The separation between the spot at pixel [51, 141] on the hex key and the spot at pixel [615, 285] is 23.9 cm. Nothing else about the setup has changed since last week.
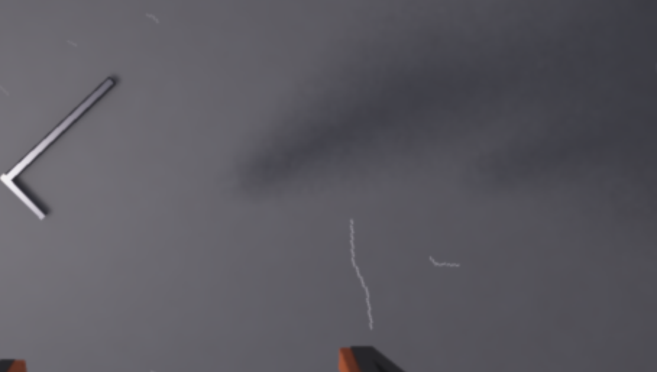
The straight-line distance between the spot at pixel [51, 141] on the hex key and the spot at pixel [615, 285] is 23.9 cm.
